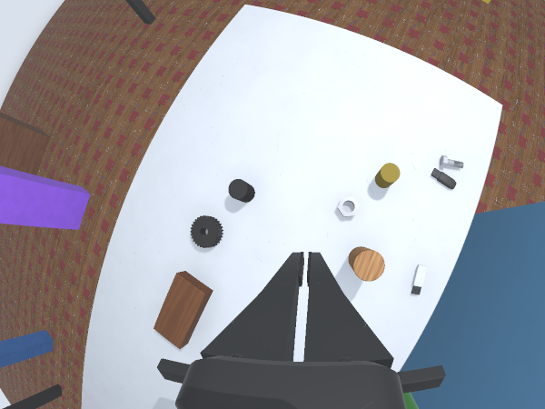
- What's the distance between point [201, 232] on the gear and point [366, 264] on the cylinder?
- 0.234 m
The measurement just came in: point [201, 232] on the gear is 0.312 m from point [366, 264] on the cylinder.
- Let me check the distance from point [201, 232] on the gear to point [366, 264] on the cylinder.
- 0.312 m
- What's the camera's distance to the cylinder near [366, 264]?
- 0.355 m
